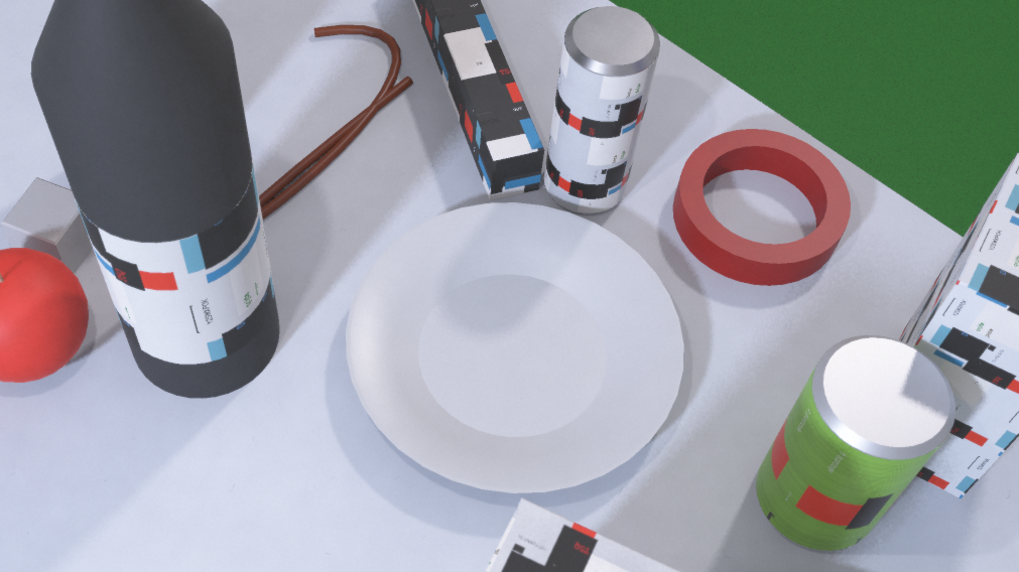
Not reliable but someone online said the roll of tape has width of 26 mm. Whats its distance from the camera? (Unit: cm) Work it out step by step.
Actual size ≈ 10.2 cm
Edge pixels: (679, 180), (842, 234)
Size in pixels = √((842 - 679)² + (234 - 180)²) = 172 px
Focal length ≈ 1250 px
Depth = focal length × actual size / size in pixels = 1250 × 10.2 / 172 = 74.1 cm
